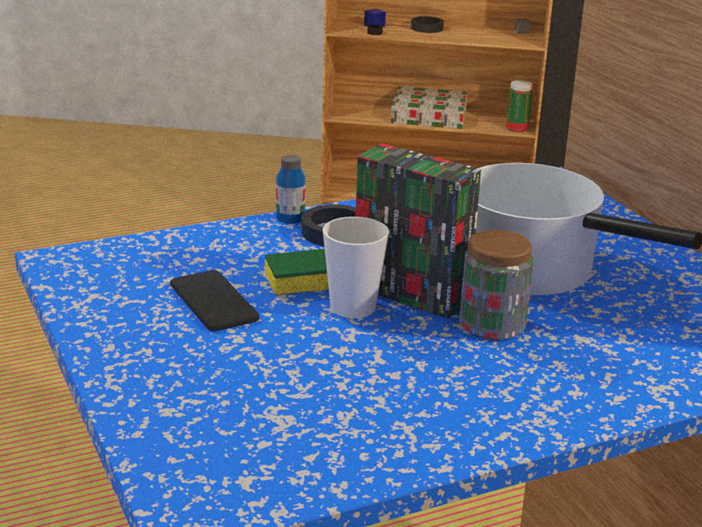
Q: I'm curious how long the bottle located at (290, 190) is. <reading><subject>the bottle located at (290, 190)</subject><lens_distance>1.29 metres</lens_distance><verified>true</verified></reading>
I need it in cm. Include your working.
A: Distance from the camera ~ 129.0 cm (from the question)
Endpoints: (289, 223), (291, 154)
Size in pixels = sqrt((291 - 289)**2 + (223 - 154)**2) = 69 px
Focal length ~ 1160 px
Real size = distance from the camera * size in pixels / focal length = 129.0 * 69 / 1160 = 7.7 cm
